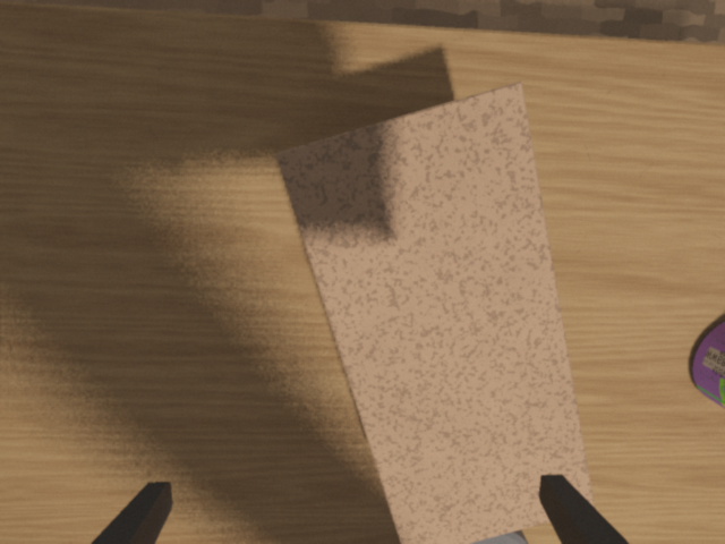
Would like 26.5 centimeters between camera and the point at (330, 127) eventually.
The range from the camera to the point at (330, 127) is 24.4 centimeters.
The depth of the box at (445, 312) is 17.7 centimeters.
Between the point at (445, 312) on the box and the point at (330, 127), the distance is 13.1 centimeters.
